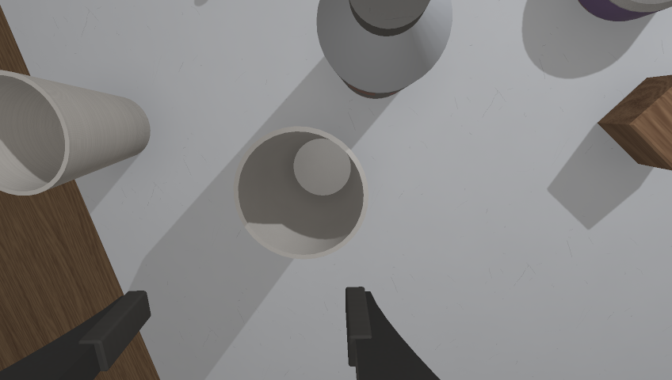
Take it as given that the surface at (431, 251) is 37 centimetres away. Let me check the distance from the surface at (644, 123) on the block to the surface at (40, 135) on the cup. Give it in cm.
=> It comes to 51 centimetres.
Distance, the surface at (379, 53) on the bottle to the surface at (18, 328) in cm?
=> Straight line: 182 centimetres.
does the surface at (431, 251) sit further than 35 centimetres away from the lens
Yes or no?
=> Yes
